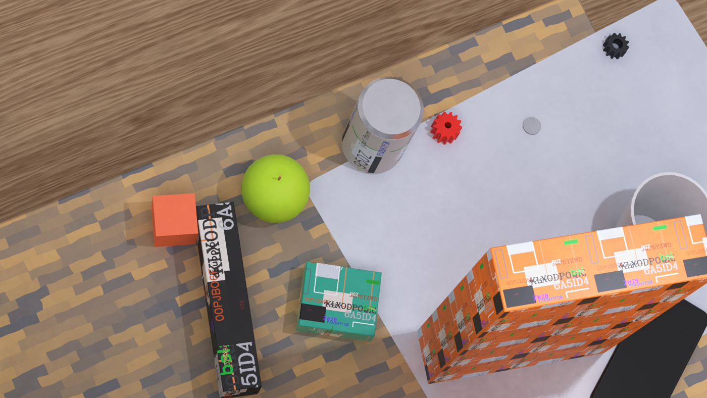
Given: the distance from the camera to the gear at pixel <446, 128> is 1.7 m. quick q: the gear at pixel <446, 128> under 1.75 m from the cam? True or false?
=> true
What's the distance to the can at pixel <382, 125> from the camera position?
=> 1.59 m
